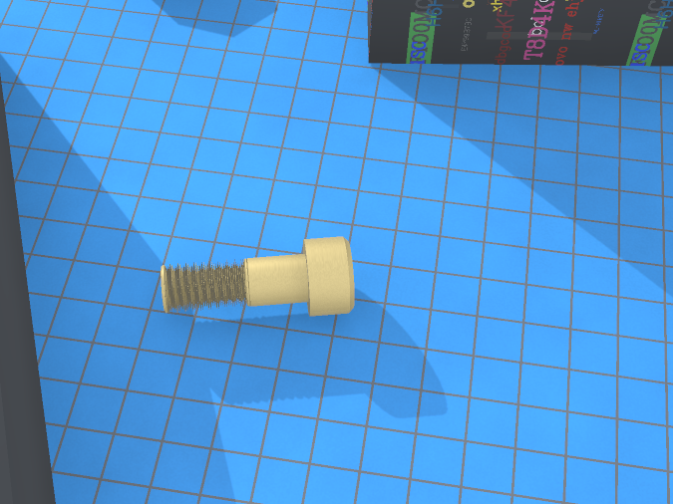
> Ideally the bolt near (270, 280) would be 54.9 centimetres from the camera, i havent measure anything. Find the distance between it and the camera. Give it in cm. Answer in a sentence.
The bolt near (270, 280) sits about 35.8 centimetres away.
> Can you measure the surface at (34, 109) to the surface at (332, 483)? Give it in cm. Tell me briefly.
18.5 centimetres or so.
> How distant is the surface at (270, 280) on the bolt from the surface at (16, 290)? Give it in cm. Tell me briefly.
About 7.7 centimetres apart.
